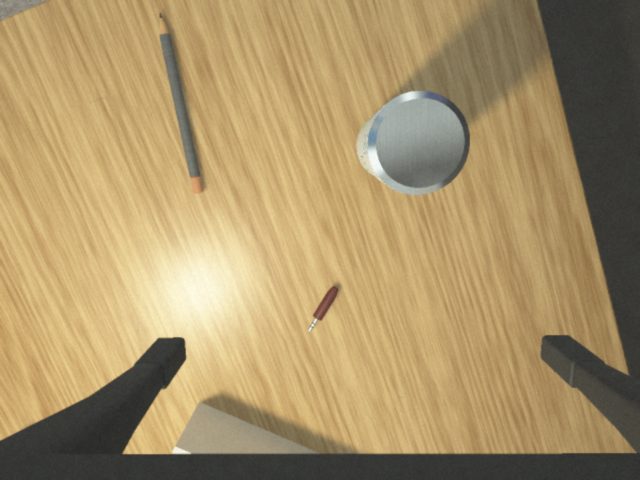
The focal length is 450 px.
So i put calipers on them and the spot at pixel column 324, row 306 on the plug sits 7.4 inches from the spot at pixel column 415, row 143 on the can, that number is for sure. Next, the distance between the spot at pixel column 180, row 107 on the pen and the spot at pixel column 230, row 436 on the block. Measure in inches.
Straight line: 10.8 inches.
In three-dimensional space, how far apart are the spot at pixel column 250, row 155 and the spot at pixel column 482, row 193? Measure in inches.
7.5 inches
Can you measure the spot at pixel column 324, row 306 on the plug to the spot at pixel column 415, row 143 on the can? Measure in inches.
It's 7.4 inches.
